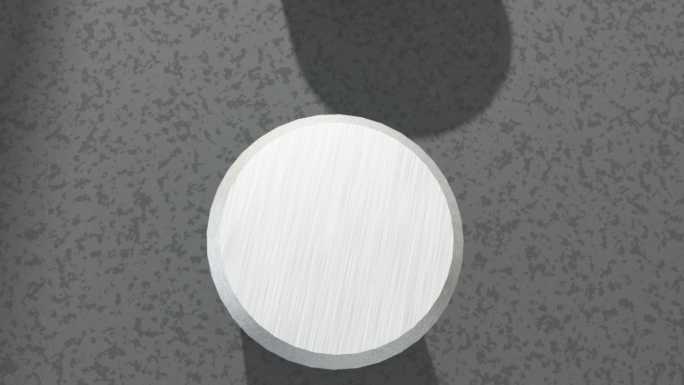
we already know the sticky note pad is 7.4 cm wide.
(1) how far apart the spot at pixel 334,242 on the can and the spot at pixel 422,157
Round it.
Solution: about 4 cm
